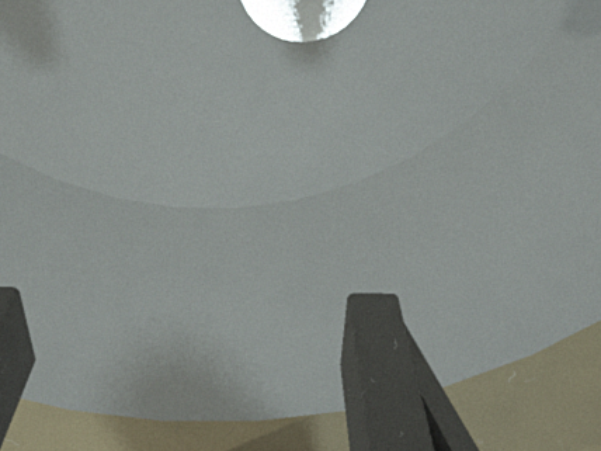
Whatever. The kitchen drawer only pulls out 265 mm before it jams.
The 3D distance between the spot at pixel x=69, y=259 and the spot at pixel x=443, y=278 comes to 77 mm.
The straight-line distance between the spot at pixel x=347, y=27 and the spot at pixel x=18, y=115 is 63 mm.
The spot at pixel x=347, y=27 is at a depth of 117 mm.
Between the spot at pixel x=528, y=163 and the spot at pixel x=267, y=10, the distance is 58 mm.
